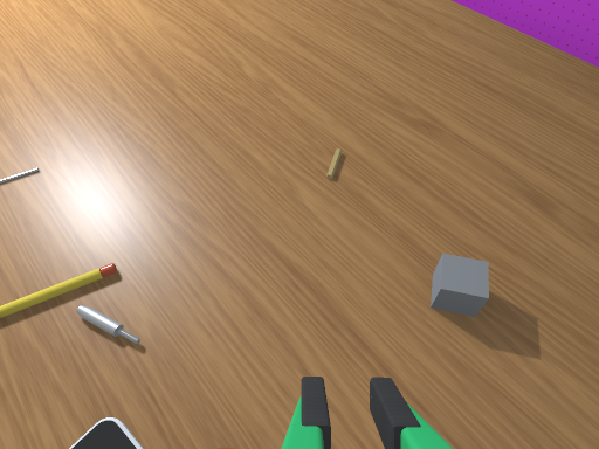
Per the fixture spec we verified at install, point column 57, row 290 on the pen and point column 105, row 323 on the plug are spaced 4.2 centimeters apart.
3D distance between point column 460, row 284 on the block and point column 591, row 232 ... 12 centimeters
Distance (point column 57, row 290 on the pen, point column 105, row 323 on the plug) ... 4.2 centimeters
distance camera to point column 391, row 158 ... 32.6 centimeters
